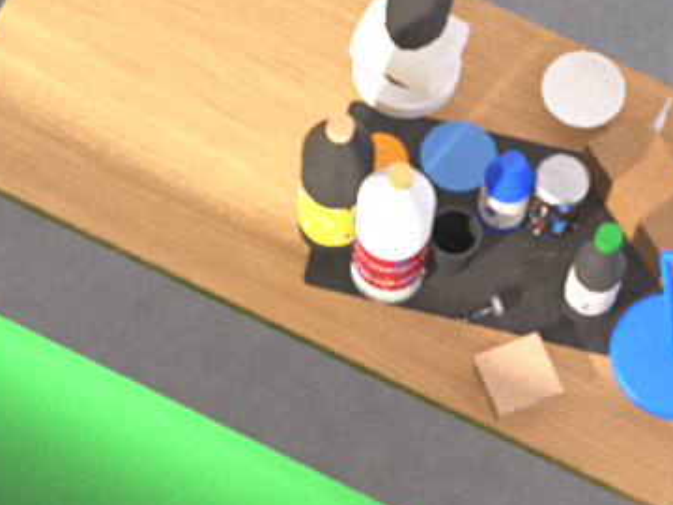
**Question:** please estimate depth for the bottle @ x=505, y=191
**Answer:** about 10.7 feet

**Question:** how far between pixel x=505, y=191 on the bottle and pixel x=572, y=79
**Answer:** about 0.8 feet

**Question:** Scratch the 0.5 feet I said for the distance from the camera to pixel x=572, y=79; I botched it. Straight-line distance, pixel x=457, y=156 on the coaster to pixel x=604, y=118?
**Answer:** about 0.6 feet

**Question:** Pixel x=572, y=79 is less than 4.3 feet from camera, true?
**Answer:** no

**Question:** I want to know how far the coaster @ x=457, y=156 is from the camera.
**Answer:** about 11.2 feet

